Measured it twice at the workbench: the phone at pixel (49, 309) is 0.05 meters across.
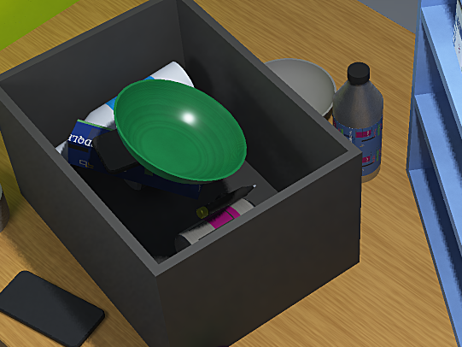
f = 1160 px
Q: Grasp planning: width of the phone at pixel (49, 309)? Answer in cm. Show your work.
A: Physical size = 5.0 cm, as given
There's nothing to calculate: the width is 5.0 cm.
